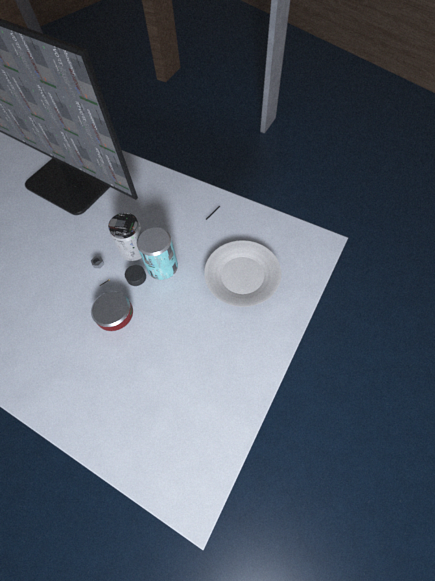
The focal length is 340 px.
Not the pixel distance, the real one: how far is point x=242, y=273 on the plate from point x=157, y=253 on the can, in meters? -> around 0.207 m
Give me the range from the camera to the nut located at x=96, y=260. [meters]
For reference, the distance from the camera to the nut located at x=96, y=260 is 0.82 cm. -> 0.82 cm can't be right. It looks like about 0.824 m.
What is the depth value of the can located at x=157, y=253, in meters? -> around 0.702 m
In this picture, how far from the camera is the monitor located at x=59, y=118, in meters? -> around 0.714 m
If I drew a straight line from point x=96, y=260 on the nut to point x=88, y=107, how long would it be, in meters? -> around 0.334 m
